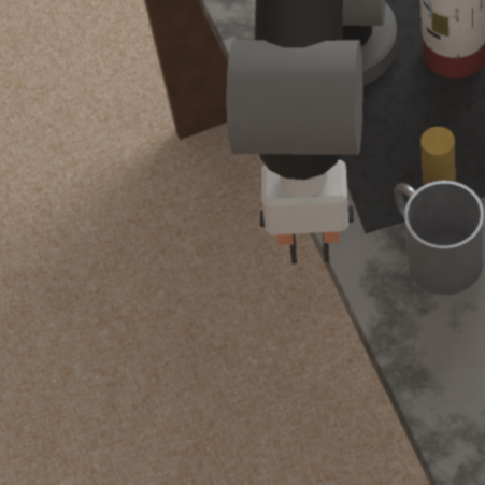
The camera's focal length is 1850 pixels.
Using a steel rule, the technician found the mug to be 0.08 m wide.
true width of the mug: 0.08 m.
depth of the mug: 2.04 m.
